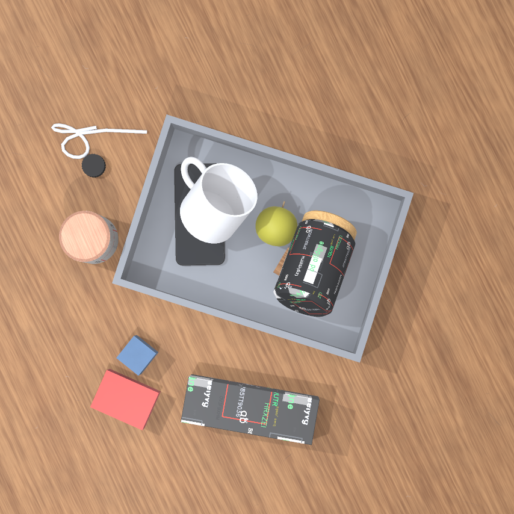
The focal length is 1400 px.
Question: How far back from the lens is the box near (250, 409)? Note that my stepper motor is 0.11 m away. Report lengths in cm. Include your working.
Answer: Real span ≈ 7.0 cm
Edge pixels: (246, 433), (254, 385)
Span in pixels = sqrt((254 - 246)^2 + (433 - 385)^2) = 49 px
Distance = focal length * real span / span in pixels = 1400 * 7.0 / 49 = 200.0 cm
